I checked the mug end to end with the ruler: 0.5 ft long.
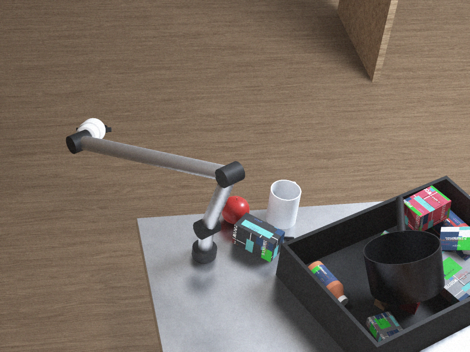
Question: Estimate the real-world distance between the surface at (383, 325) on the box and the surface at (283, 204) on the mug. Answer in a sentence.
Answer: Going straight from the surface at (383, 325) on the box to the surface at (283, 204) on the mug covers 1.6 ft.

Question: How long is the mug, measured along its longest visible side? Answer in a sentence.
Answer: The overall length of the mug works out to 0.5 ft.

